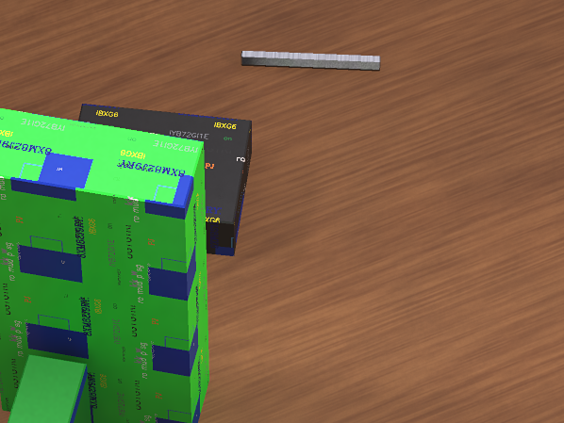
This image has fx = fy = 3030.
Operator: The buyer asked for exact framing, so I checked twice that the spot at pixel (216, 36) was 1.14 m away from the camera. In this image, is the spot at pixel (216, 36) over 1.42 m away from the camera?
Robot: no
